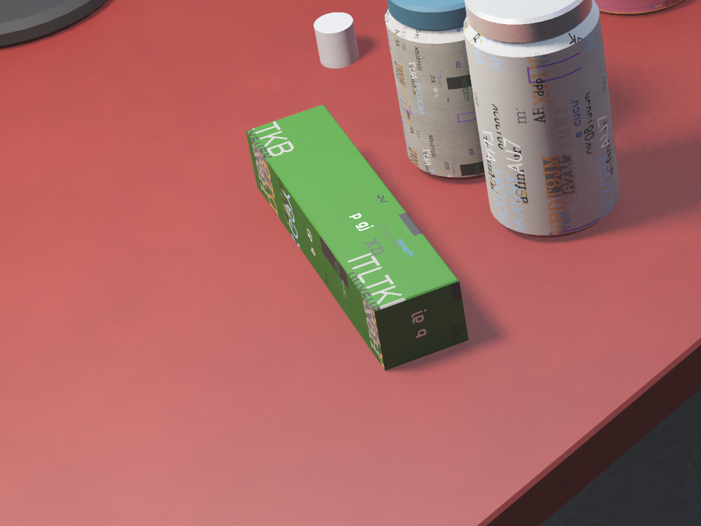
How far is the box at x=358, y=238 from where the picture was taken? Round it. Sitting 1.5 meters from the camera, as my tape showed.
1.5 meters
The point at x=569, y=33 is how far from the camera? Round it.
roughly 1.5 meters
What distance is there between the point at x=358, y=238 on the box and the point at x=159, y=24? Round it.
roughly 0.3 meters
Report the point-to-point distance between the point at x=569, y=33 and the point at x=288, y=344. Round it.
roughly 0.2 meters
